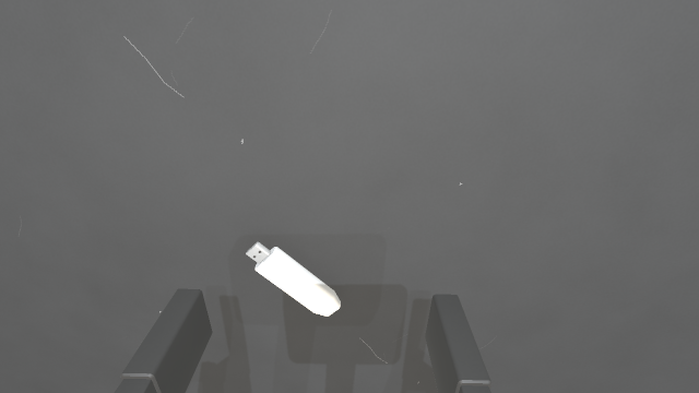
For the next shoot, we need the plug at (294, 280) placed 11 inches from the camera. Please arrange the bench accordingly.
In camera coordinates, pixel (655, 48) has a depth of 3.7 inches.
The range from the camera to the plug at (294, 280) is 5.3 inches.
